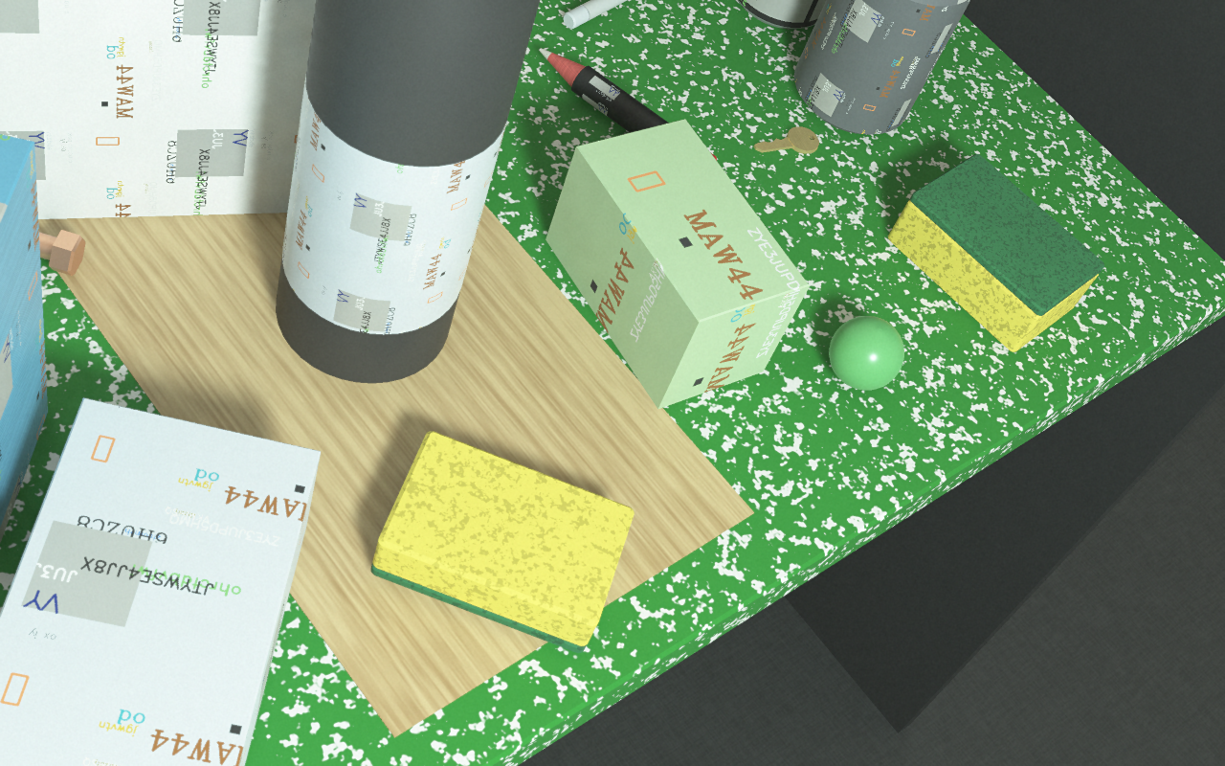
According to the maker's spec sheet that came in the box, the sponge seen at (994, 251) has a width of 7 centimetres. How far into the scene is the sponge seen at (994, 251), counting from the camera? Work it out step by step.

True size ~ 7.0 cm (your figure)
Edge pixels: (951, 296), (1035, 203)
Apparent size = sqrt((1035 - 951)**2 + (296 - 203)**2) = 125 px
Focal length ~ 1590 px
Distance from the camera = focal length * true size / apparent size = 1590 * 7.0 / 125 = 89.0 cm
